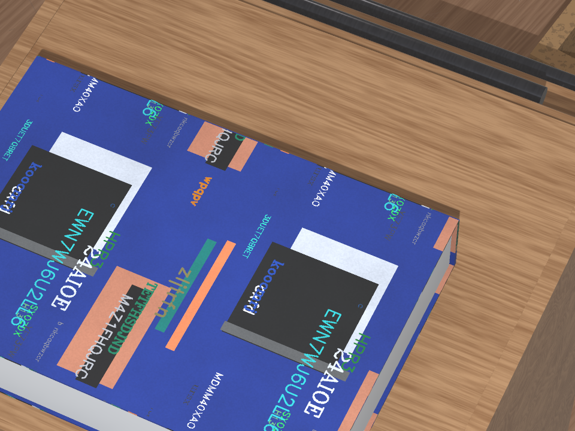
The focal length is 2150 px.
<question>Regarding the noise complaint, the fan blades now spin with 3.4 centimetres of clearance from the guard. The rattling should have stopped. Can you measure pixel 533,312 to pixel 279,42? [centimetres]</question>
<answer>Approx. 17 centimetres.</answer>
